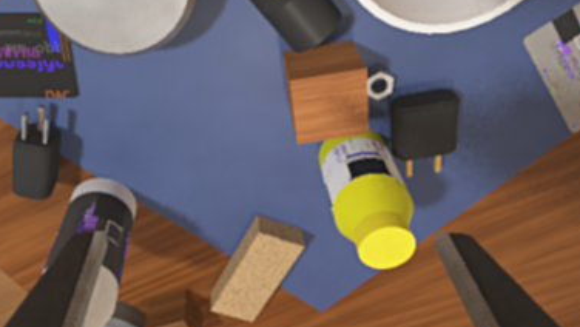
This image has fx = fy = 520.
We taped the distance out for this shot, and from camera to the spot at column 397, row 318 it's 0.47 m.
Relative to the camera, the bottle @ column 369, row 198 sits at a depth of 0.293 m.
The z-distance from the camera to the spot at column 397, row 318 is 0.47 m.
